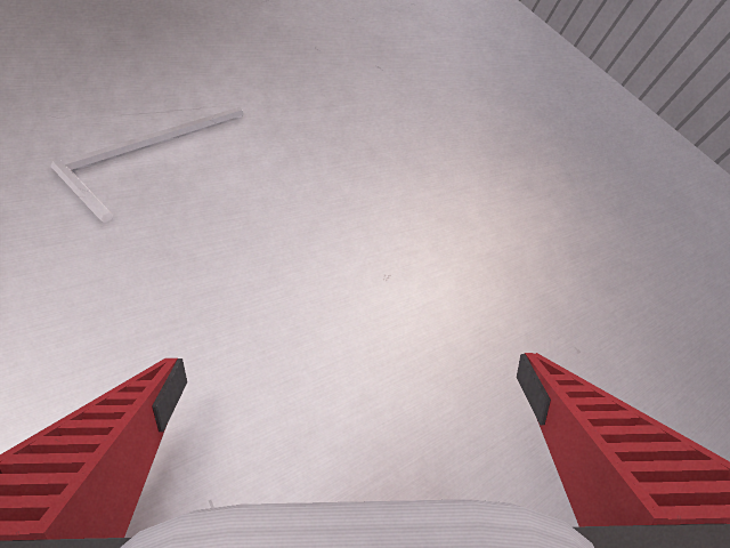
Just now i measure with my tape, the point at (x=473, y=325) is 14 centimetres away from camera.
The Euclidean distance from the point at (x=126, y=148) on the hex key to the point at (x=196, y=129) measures 2.4 centimetres.
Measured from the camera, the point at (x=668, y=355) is 15.9 centimetres away.
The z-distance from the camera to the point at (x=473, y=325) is 14 centimetres.
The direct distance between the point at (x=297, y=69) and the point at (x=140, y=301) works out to 13 centimetres.
